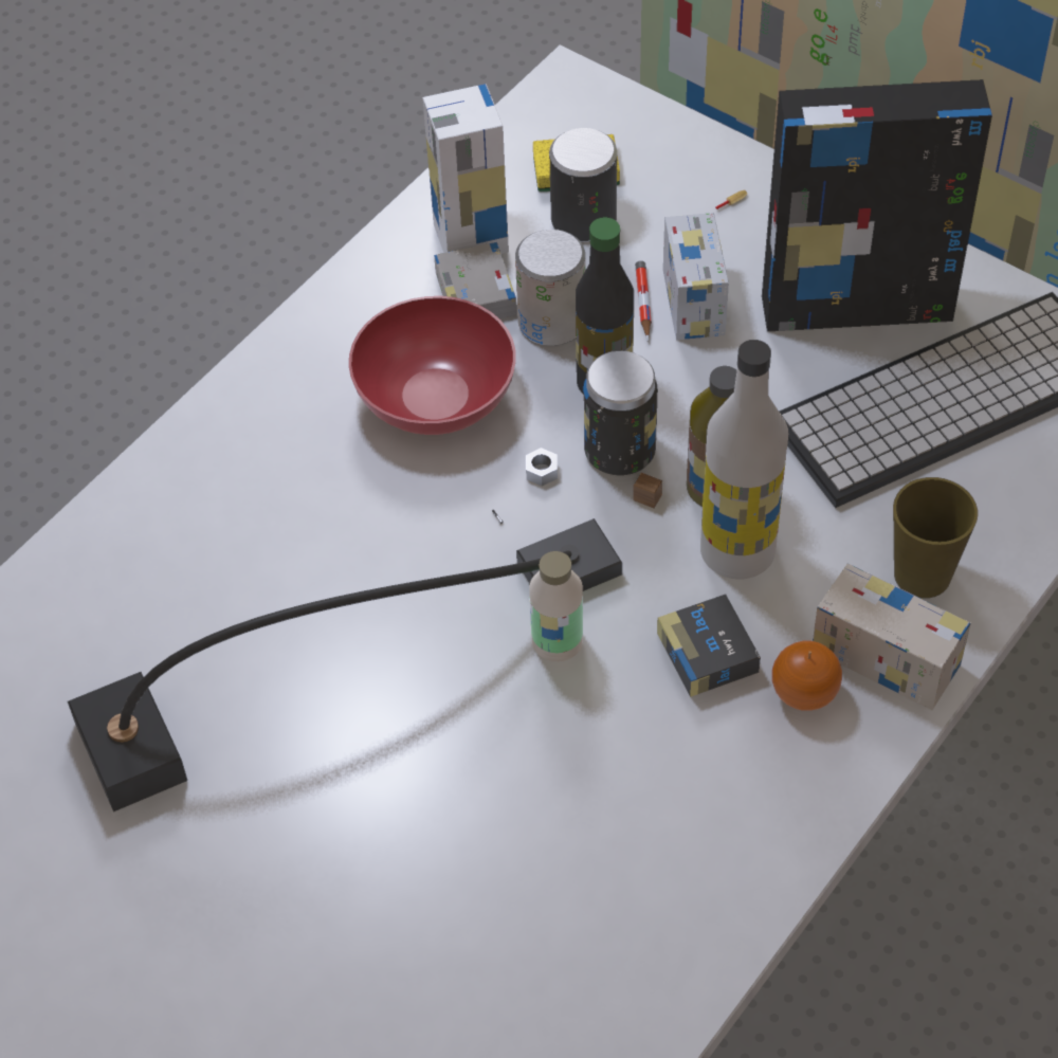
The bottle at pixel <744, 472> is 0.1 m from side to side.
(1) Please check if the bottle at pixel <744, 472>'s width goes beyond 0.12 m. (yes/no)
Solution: No.
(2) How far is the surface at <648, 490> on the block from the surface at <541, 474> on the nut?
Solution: 0.15 m.
